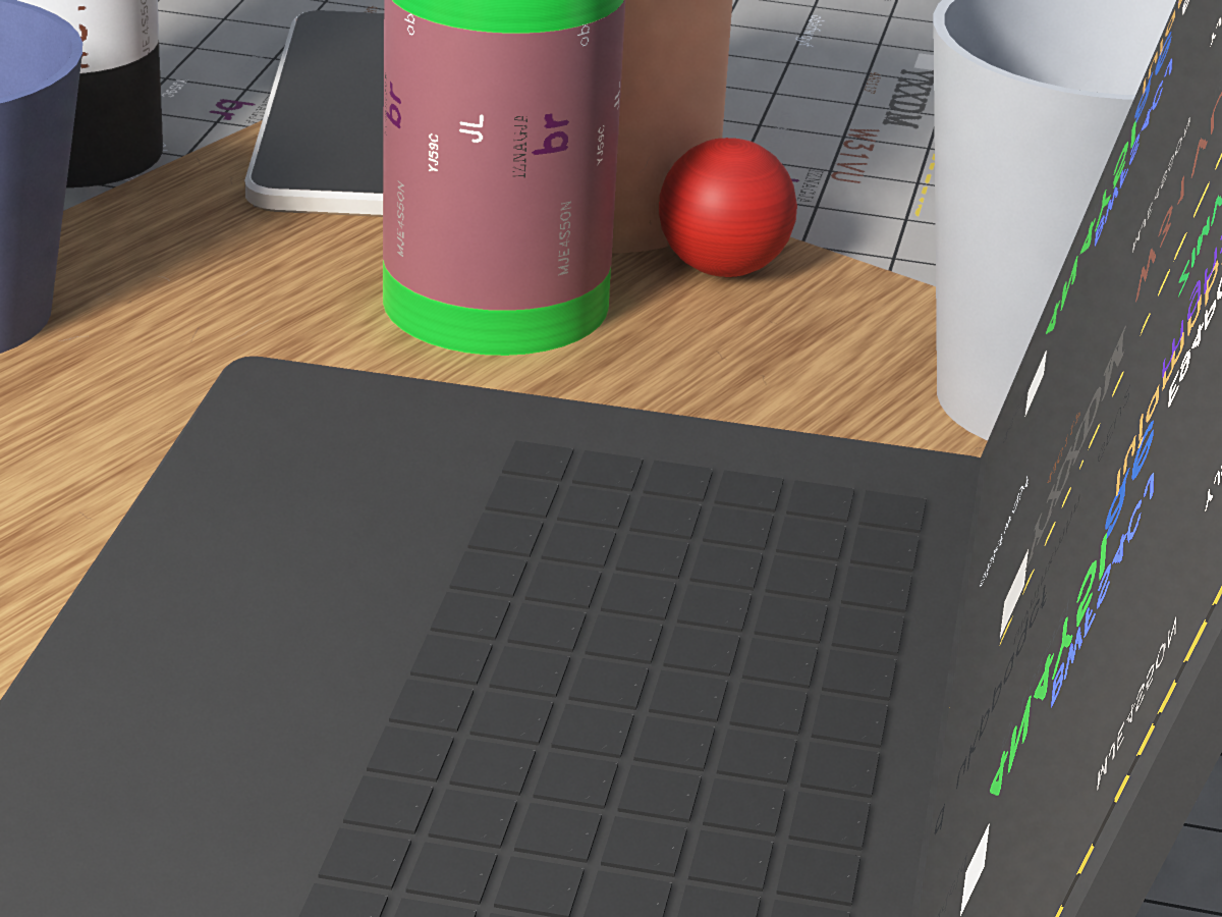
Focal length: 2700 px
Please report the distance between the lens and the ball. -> 32.2 inches.
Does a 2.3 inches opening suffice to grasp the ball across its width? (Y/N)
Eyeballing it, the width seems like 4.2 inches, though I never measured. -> Y.
